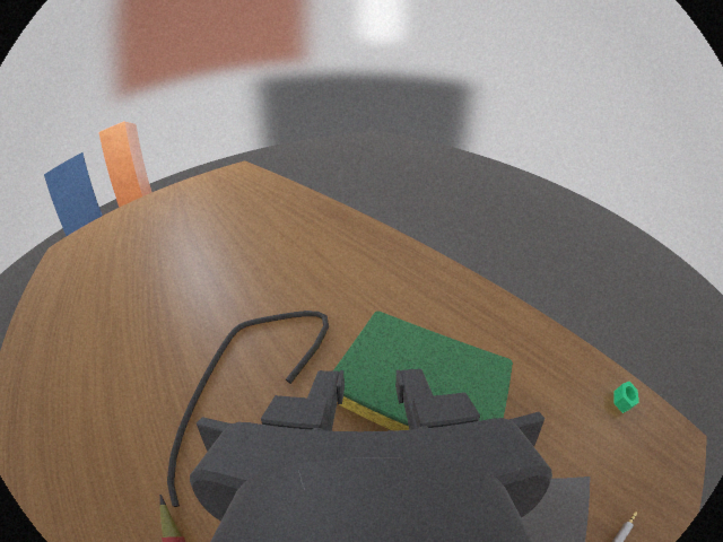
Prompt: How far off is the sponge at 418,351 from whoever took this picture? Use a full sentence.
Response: The sponge at 418,351 sits 0.168 meters from the camera.

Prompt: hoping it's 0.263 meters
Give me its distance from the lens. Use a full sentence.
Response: Relative to the camera, the sponge at 418,351 sits at a depth of 0.168 meters.

